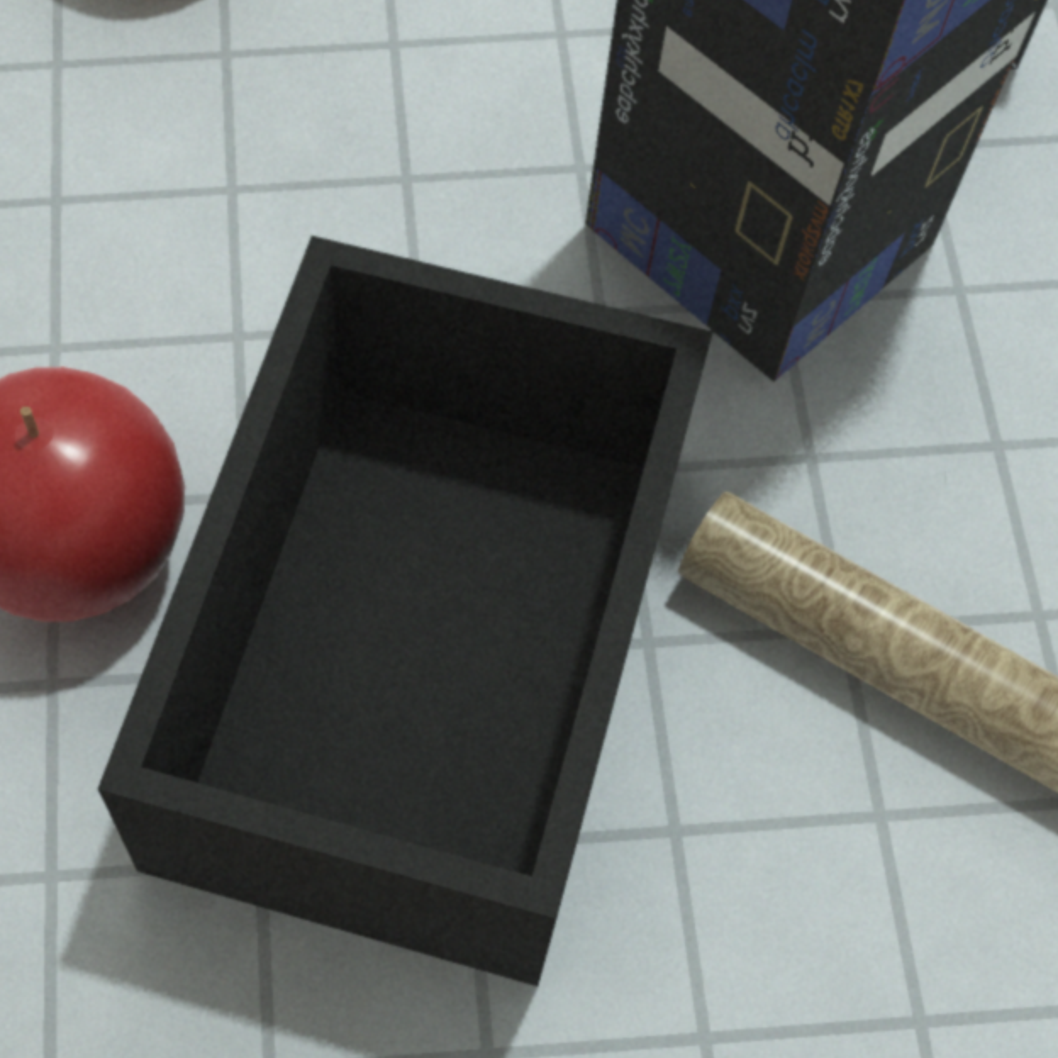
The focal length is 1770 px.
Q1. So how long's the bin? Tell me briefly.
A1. Probably 6.4 in.

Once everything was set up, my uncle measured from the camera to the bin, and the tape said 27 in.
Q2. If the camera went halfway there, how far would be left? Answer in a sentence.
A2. That comes to 13.5 in.

